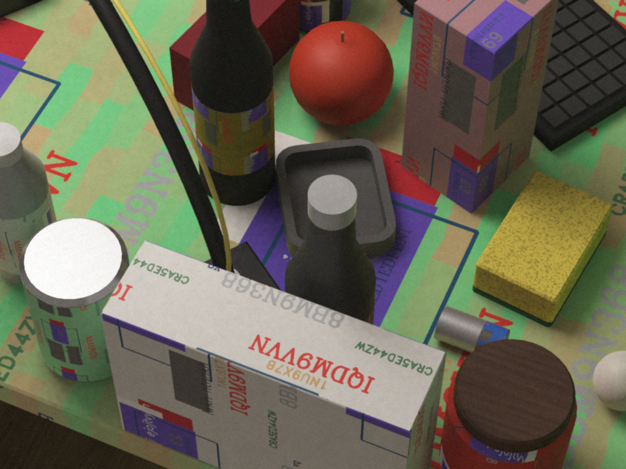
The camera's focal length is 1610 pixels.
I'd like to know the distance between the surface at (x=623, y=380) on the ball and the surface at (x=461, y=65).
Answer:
Approx. 24.9 cm
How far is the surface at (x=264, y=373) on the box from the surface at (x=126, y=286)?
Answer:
Approx. 10.9 cm
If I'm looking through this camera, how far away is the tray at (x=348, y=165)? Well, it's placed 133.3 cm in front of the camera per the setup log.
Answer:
133.3 cm
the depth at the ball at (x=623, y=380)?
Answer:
Approx. 117.4 cm
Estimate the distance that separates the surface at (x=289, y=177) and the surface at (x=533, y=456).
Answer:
Approx. 35.1 cm
